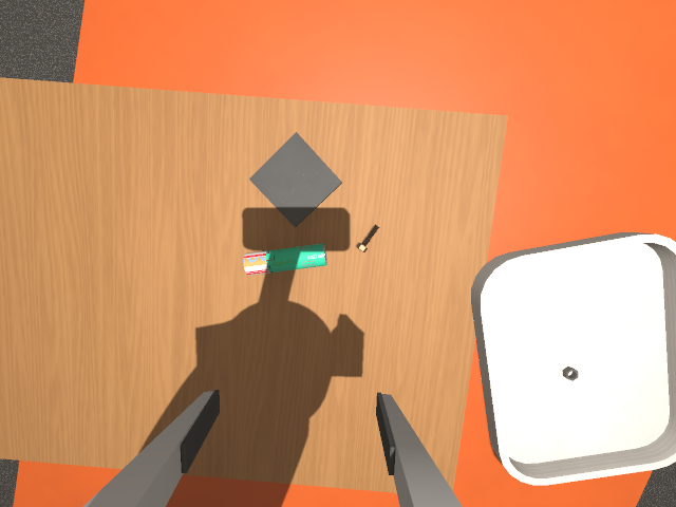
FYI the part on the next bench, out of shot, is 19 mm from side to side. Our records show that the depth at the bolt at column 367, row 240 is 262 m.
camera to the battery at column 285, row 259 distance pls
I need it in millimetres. About 253 mm from the camera.
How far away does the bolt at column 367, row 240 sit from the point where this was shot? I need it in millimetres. That 262 m doesn't fit this picture. I'd estimate 262 mm.
